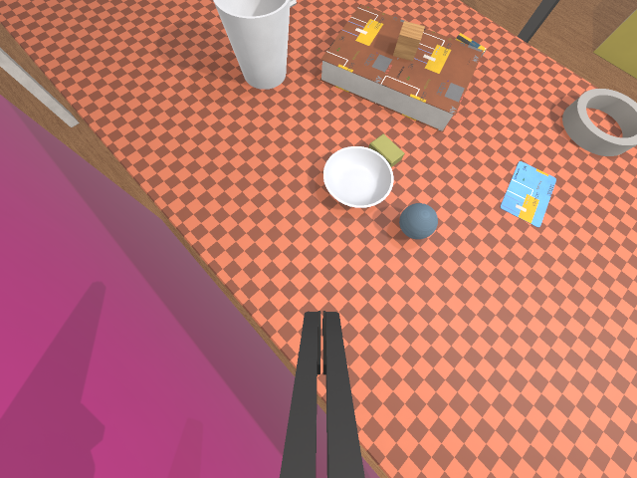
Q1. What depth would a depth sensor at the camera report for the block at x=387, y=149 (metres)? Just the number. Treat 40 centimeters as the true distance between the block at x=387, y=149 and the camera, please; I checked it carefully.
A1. 0.4

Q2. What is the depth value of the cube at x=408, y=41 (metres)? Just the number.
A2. 0.41

